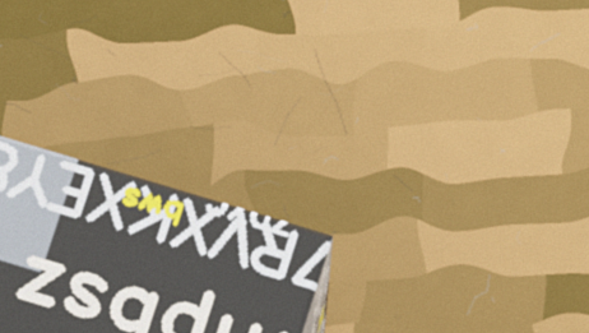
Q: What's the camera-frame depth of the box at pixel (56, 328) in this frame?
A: approximately 77.5 cm
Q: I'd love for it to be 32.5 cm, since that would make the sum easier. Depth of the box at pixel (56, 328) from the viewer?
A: approximately 77.5 cm
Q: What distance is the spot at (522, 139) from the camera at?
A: approximately 96.3 cm
